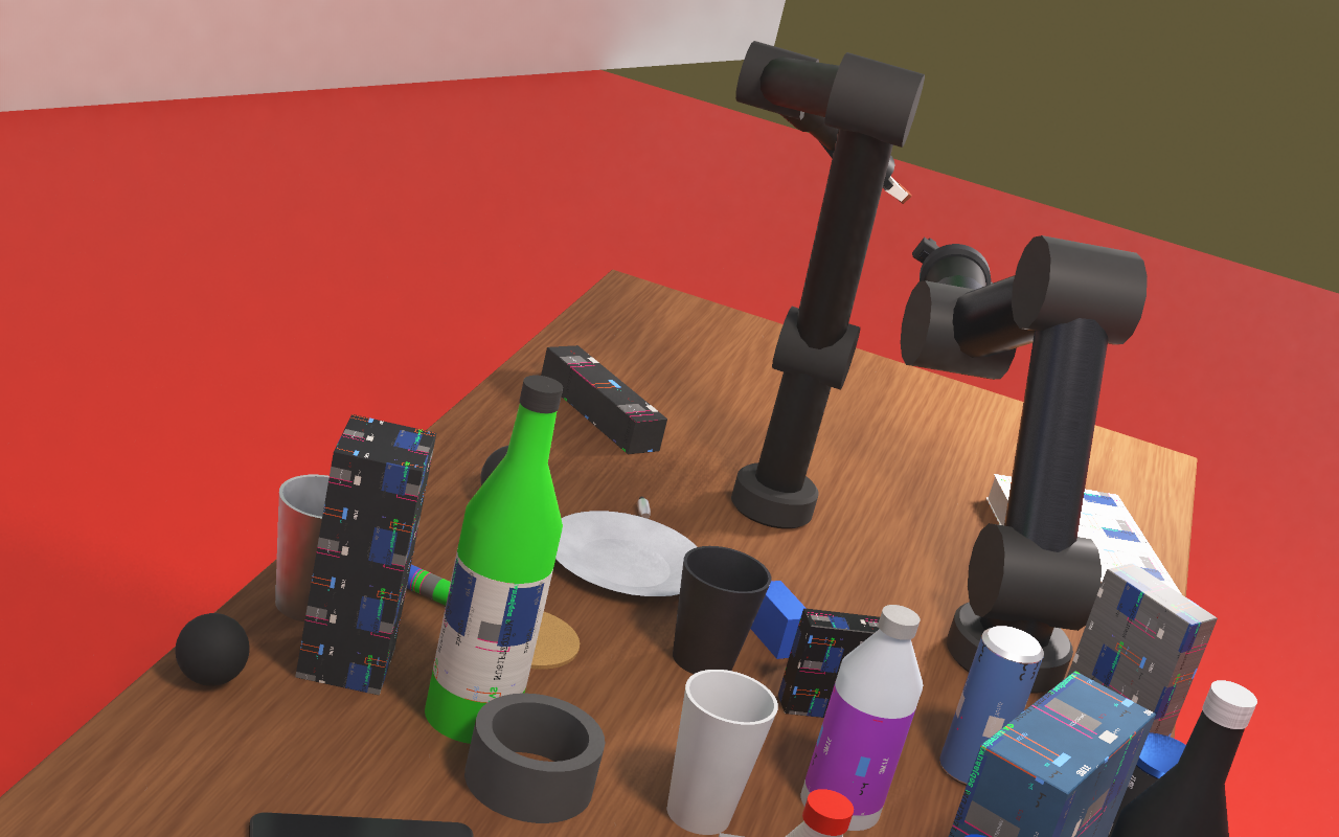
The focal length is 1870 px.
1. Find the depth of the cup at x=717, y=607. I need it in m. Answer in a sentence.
The camera depth at the cup at x=717, y=607 is 1.61 m.
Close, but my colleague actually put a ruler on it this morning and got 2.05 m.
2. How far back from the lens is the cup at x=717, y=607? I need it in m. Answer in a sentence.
The depth of the cup at x=717, y=607 is 2.05 m.
